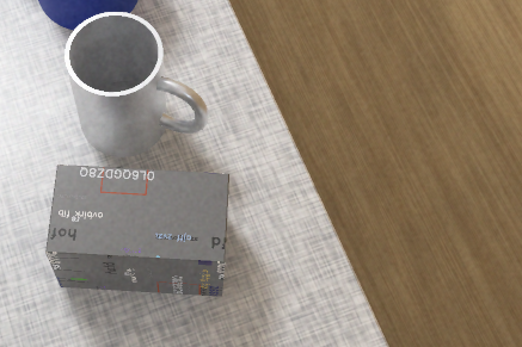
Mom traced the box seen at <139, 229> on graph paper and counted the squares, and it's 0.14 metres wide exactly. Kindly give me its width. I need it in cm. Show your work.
True span: about 14.0 cm, as given
Answer: 14.0 cm
